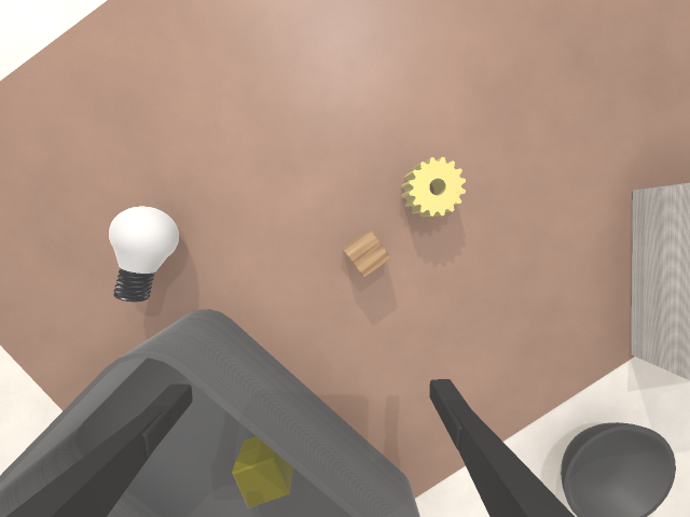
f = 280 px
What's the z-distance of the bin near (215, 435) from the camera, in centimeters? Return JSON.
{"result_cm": 18.5}
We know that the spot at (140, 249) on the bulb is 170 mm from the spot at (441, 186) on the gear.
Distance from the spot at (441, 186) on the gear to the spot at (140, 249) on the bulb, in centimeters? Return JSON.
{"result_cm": 17}
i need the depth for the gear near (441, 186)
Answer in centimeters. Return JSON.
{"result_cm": 16.6}
